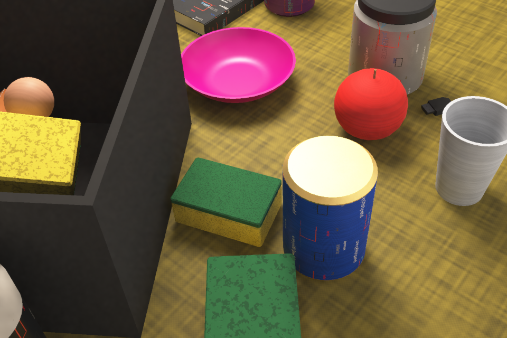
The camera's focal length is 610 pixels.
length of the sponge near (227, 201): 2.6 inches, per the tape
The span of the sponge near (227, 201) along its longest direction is 2.6 inches.
